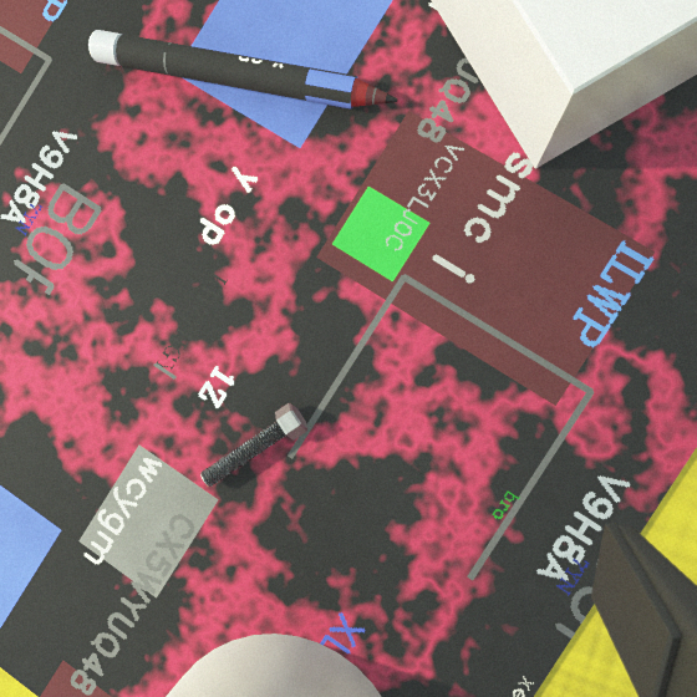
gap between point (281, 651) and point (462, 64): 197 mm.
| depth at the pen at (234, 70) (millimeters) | 215 |
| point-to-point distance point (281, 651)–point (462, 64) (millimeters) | 197 |
